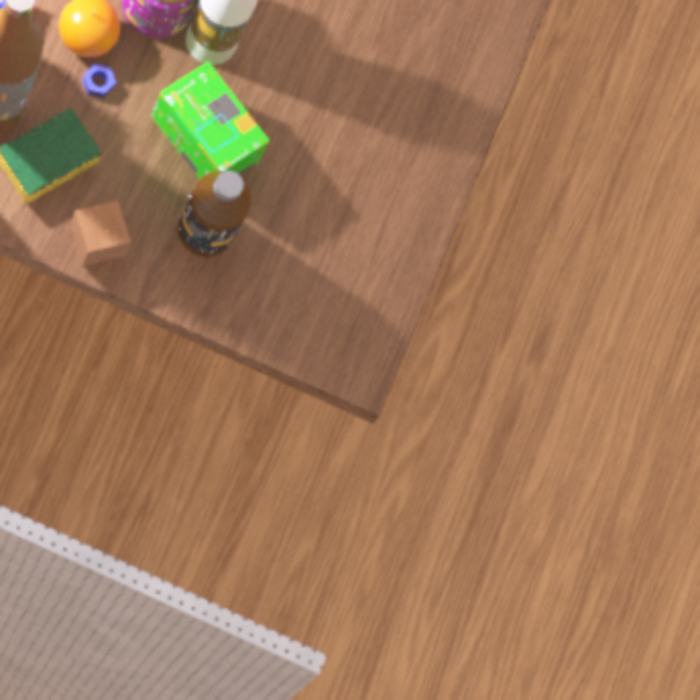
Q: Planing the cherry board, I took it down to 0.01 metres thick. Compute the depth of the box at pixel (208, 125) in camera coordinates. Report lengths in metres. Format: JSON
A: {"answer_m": 3.13}
